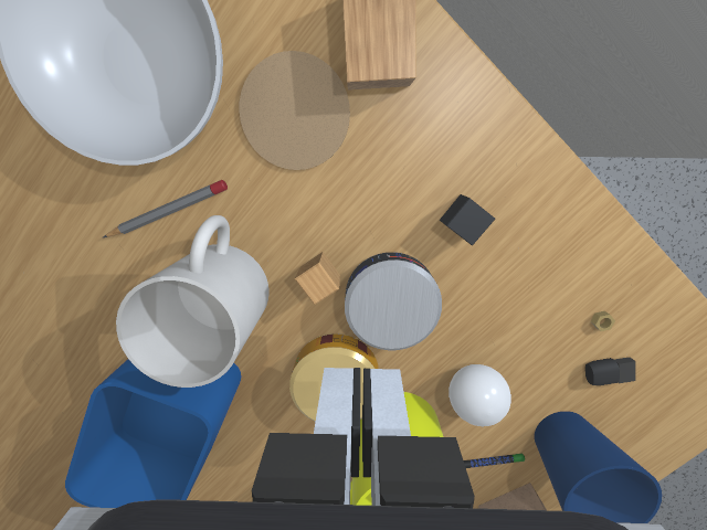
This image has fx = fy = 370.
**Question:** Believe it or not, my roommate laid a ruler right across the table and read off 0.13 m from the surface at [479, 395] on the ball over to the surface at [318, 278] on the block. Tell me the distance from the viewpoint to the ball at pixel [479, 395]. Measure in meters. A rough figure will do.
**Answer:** The scene depth at the ball at pixel [479, 395] is 0.24 m.

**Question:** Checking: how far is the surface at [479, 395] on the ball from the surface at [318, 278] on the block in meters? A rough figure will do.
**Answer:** The surface at [479, 395] on the ball and the surface at [318, 278] on the block are 0.13 m apart.

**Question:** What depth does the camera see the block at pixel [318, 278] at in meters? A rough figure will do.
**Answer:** The range from the camera to the block at pixel [318, 278] is 0.23 m.

